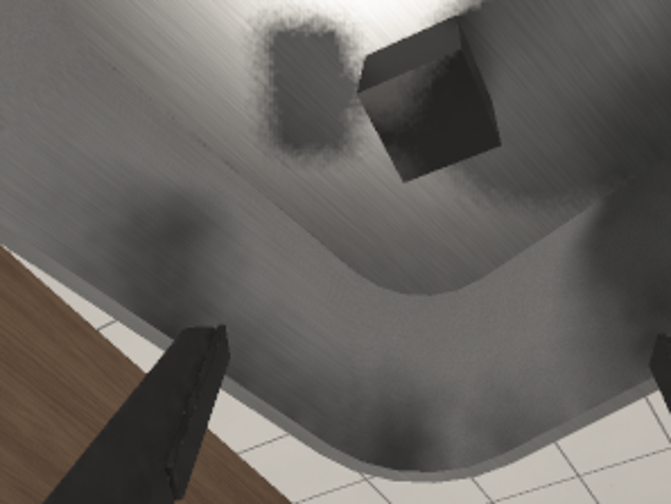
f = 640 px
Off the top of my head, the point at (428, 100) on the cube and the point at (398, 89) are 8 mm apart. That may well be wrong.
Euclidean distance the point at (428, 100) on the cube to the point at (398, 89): 9 mm
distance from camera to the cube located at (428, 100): 171 mm
